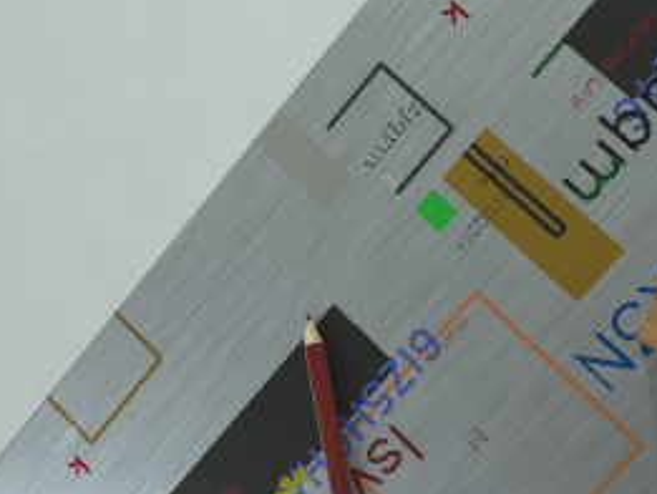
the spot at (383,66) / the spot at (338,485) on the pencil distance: 157mm
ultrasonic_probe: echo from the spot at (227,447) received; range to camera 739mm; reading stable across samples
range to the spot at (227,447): 739mm
